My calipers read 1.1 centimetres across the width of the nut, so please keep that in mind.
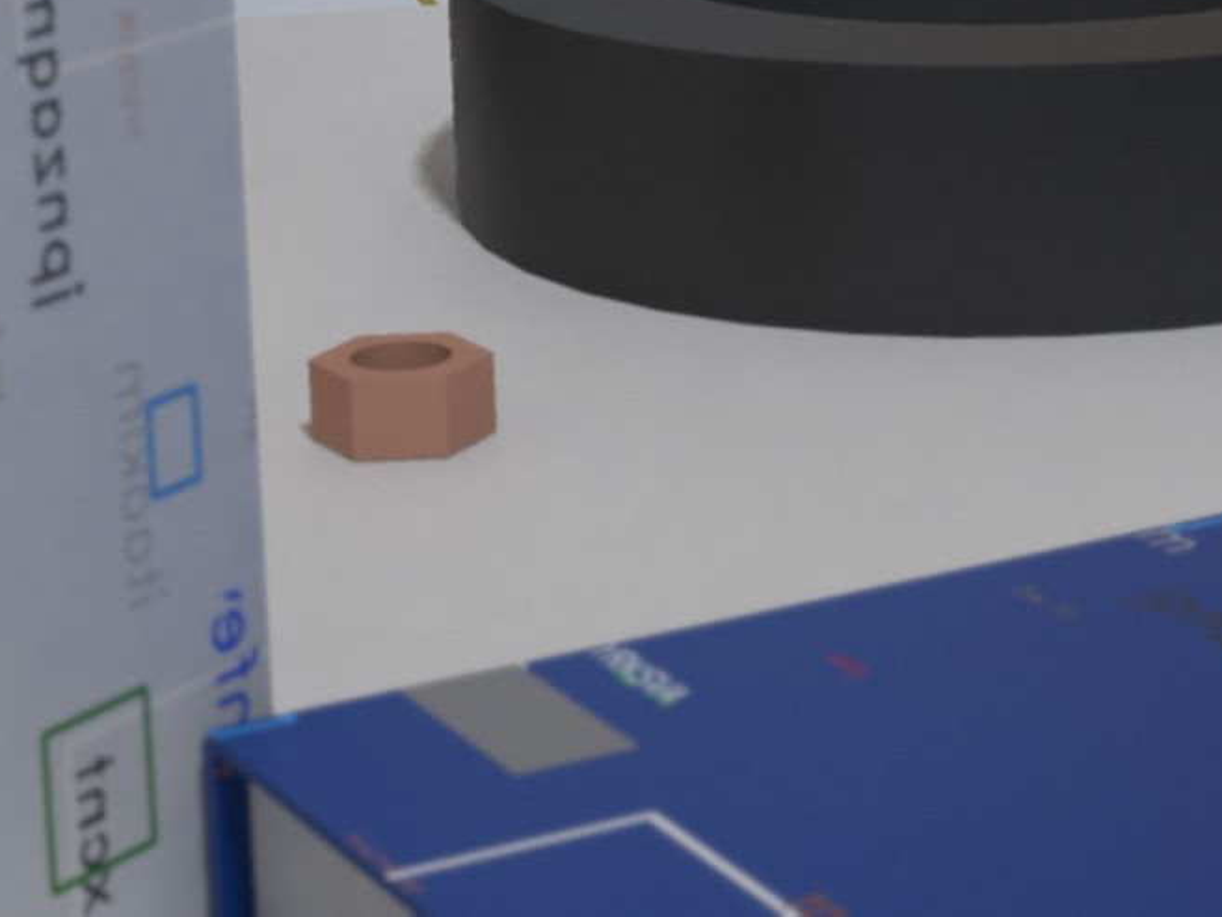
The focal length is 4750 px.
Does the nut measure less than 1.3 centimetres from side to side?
yes
